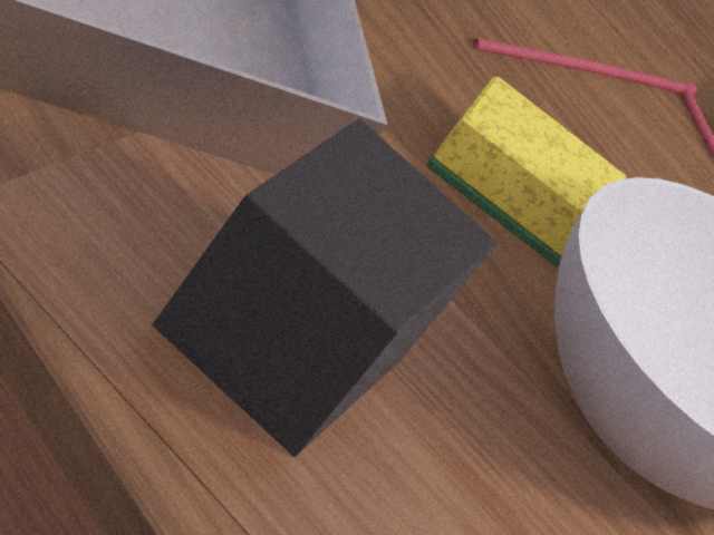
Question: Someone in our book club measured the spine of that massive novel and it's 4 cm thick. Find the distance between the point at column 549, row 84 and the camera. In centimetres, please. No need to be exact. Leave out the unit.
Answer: 126

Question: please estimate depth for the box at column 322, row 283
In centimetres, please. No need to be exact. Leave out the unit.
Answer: 88

